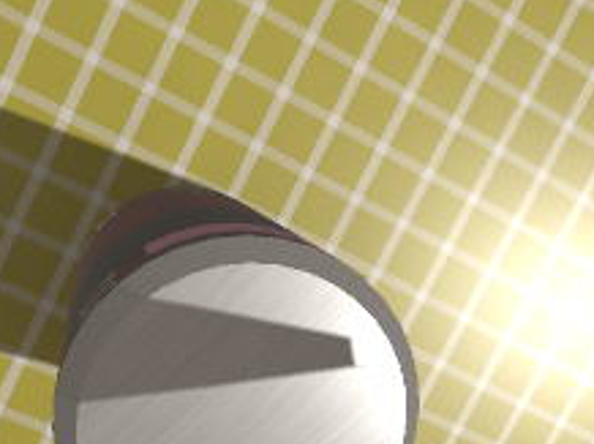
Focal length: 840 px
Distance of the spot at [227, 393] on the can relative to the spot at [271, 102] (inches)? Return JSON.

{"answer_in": 5.4}

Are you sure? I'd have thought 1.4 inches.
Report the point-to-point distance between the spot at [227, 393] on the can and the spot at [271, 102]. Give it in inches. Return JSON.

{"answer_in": 5.4}

